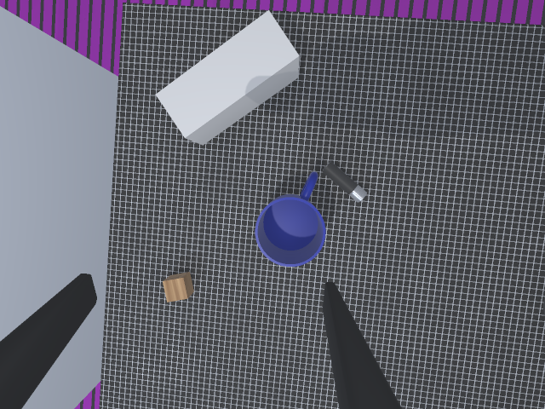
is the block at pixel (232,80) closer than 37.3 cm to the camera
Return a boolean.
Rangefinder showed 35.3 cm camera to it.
True

